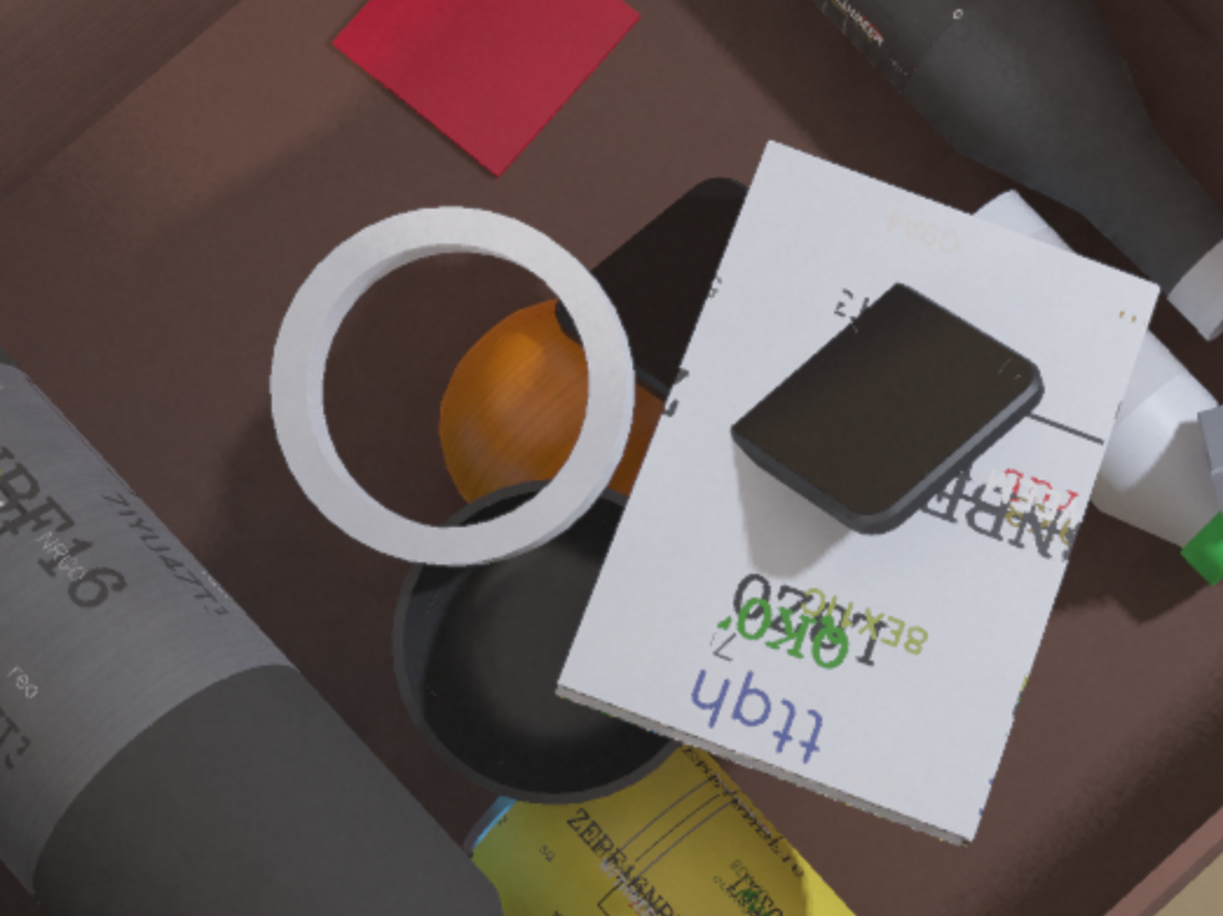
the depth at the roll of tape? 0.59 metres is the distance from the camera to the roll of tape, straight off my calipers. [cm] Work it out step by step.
Distance from the camera: about 59.0 cm (as stated)
There's nothing to calculate: the depth is 59.0 cm.
